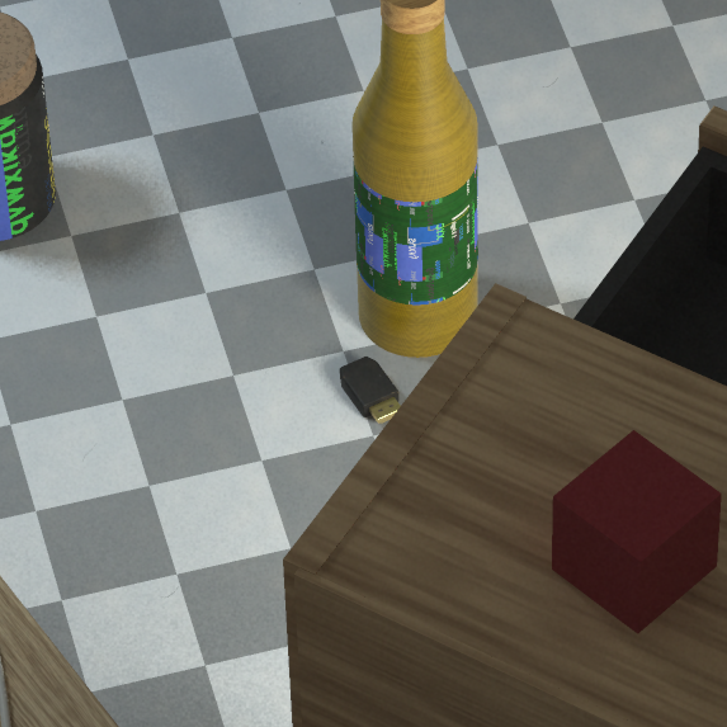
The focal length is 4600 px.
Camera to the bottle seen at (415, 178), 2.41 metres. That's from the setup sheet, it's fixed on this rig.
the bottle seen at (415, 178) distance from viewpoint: 2.41 metres
